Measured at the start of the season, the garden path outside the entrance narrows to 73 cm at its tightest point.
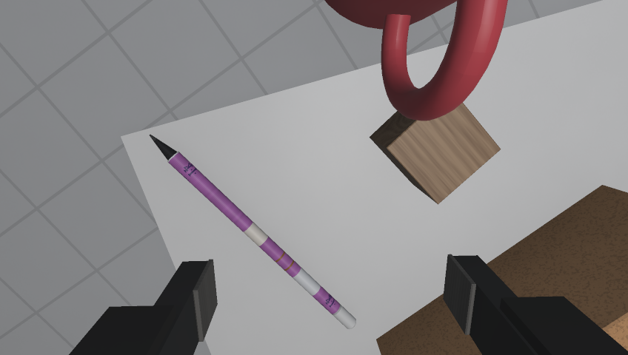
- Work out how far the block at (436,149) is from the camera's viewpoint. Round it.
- 14 cm.
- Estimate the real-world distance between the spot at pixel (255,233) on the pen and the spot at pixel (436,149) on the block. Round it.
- 9 cm.
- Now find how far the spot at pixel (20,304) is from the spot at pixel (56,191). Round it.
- 7 cm.
